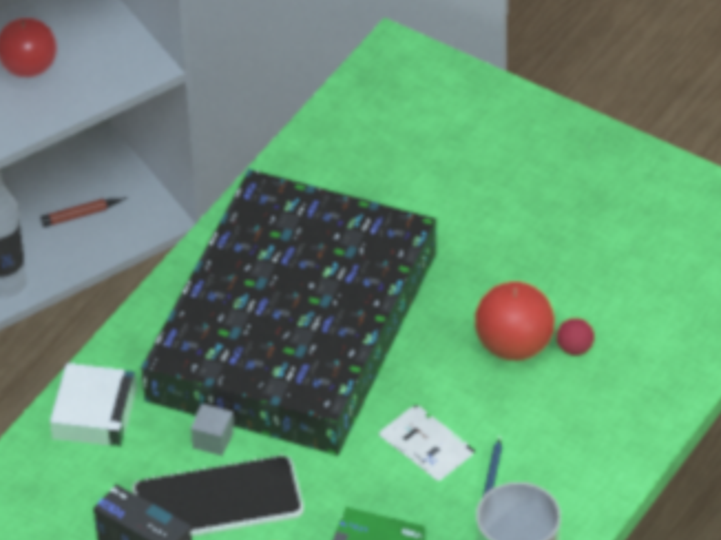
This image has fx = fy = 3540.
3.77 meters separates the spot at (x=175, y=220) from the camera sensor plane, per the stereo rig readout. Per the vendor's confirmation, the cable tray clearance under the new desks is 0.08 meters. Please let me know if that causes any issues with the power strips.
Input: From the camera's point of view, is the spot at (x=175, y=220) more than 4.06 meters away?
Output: no
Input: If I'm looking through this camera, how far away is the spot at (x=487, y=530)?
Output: 2.75 meters
